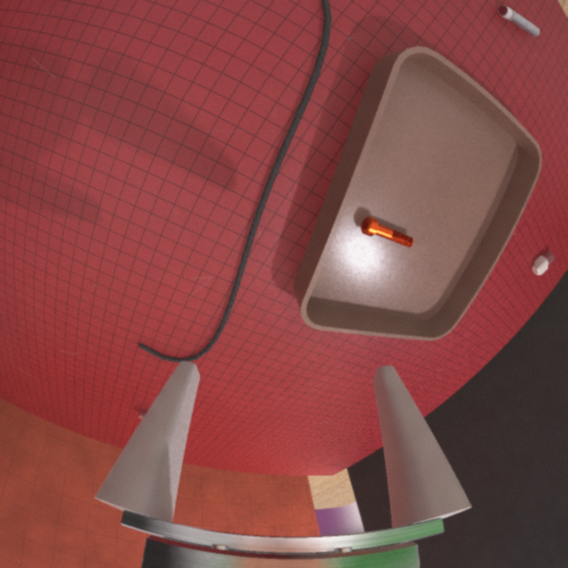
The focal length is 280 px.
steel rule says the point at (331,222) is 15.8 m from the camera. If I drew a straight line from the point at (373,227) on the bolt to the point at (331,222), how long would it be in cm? 3.3 cm
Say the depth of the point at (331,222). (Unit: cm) Roughly 15.8 cm. The 15.8 m figure must have the wrong number or unit.
